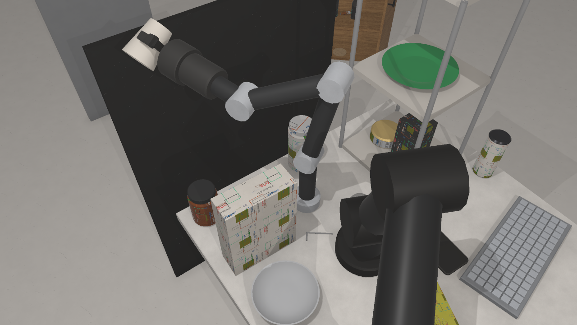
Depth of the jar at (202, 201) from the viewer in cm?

98.4 cm

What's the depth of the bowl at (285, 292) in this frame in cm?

94.6 cm

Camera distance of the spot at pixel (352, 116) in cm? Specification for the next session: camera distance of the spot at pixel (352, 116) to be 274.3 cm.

260.3 cm

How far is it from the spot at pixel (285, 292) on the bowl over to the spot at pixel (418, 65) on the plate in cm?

59.3 cm

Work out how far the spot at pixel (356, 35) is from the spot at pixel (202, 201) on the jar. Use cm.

49.8 cm

